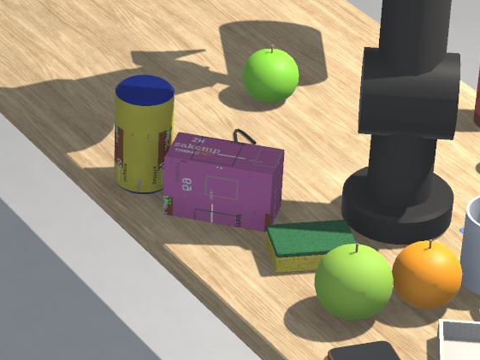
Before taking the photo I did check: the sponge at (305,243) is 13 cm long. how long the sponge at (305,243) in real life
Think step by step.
True size: about 13.0 cm (from the question)
So the length is 13.0 cm.
